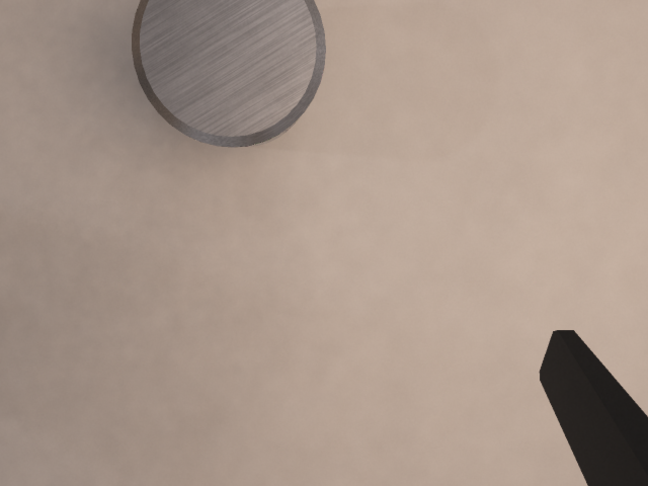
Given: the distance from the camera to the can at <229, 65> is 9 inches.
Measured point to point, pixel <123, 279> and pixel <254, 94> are 8 inches apart.
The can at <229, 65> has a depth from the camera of 9 inches.
